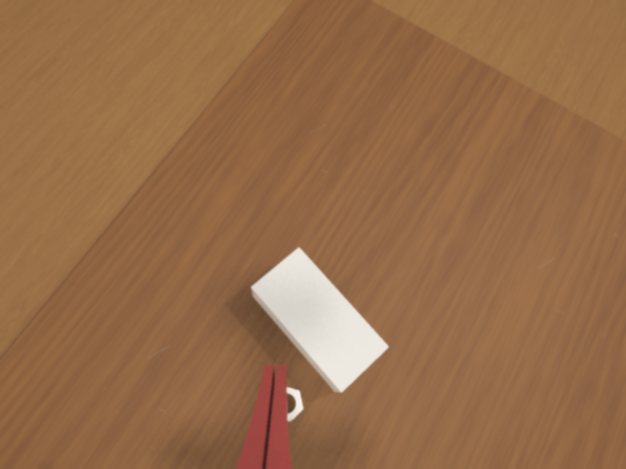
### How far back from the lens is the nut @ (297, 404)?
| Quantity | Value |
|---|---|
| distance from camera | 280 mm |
The stated value is 280 mm.

